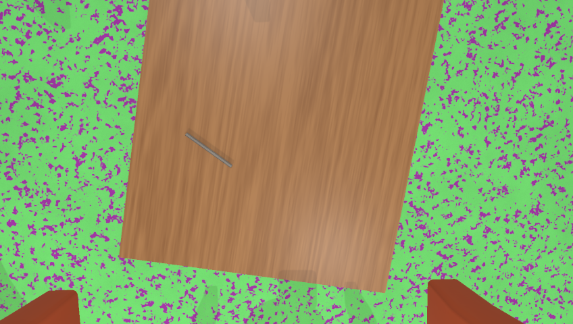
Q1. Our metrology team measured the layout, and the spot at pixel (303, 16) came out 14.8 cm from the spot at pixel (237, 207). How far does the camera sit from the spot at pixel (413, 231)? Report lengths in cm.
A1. 28.8 cm.

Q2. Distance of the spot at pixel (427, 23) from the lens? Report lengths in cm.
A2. 26.9 cm from the camera.

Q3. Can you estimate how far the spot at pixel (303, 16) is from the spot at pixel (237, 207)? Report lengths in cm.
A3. I get 14.8 cm.

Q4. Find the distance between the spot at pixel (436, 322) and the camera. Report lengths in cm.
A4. 8.9 cm from the camera.

